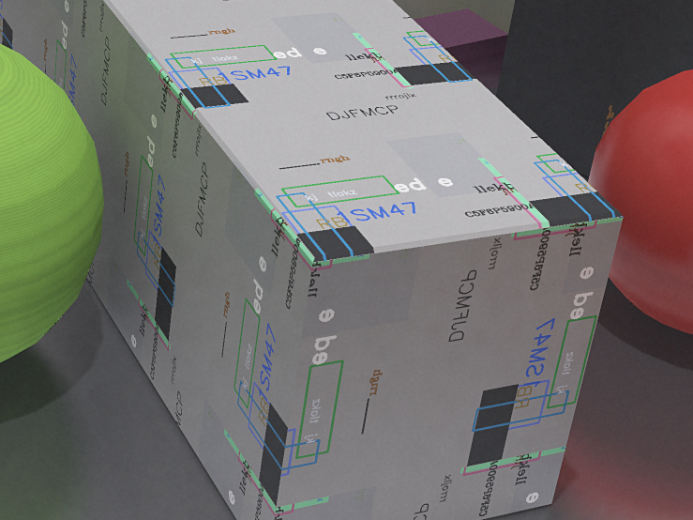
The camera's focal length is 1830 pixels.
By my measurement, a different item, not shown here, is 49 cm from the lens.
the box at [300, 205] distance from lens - 33 cm
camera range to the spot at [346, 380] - 34 cm
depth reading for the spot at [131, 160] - 39 cm
